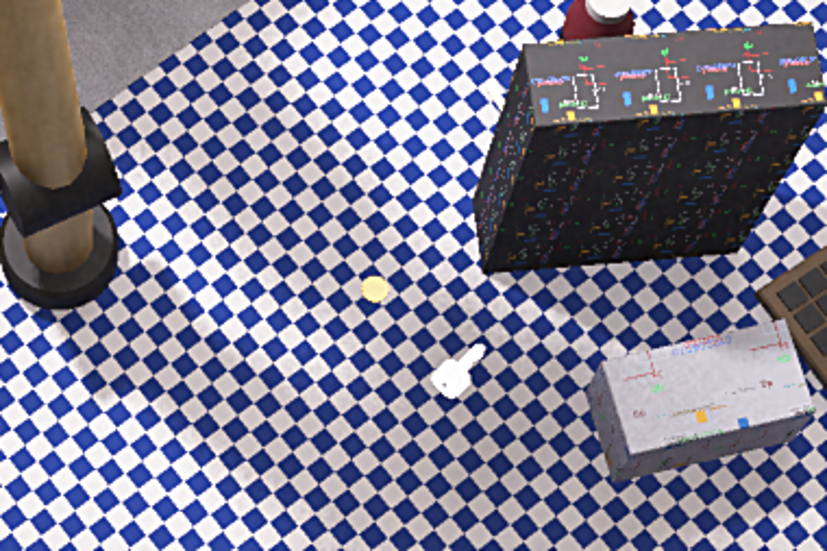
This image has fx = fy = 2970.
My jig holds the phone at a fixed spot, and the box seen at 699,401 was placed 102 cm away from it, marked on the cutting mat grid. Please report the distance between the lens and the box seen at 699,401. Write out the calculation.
Distance from the camera = 102.0 cm (given)
There's nothing to calculate: the depth is 102.0 cm.
